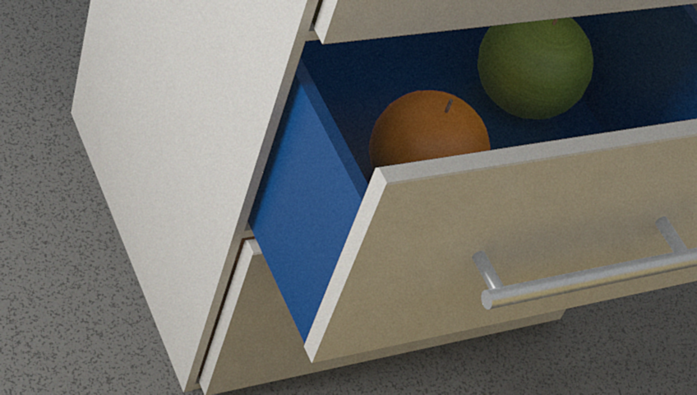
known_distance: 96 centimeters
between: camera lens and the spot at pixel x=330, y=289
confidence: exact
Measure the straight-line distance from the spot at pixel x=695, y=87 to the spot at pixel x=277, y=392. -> About 41.6 centimeters.
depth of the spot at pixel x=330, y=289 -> 96 centimeters.
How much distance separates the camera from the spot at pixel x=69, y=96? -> About 139.2 centimeters.
